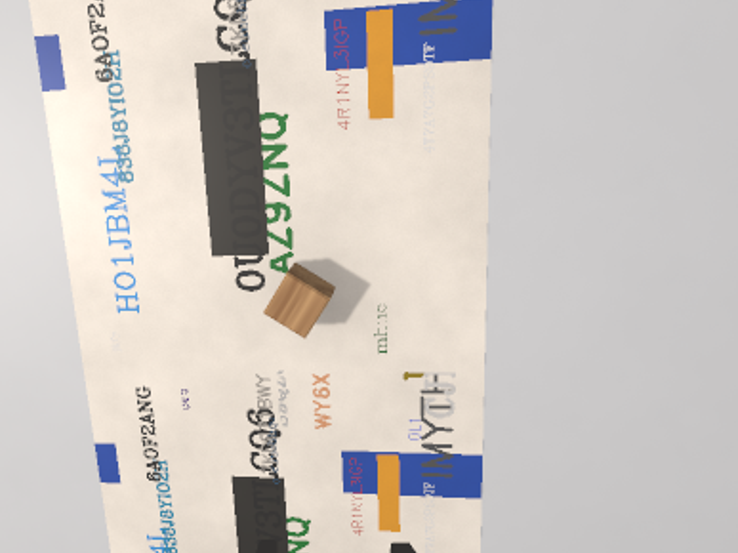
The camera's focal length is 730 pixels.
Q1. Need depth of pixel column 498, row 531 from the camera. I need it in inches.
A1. It's roughly 17 inches from the lens.

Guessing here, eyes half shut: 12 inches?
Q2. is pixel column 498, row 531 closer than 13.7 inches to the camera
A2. no

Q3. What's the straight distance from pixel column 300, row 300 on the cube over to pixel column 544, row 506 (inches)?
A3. Around 7.3 inches, point to point.

